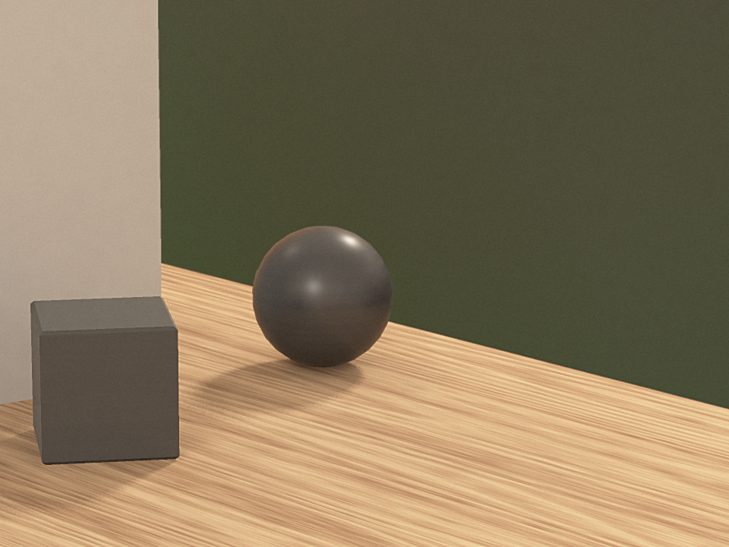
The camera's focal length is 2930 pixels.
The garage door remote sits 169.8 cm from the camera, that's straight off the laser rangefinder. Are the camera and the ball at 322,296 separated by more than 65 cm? Yes
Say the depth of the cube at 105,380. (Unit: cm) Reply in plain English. It's roughly 90.9 cm from the lens.
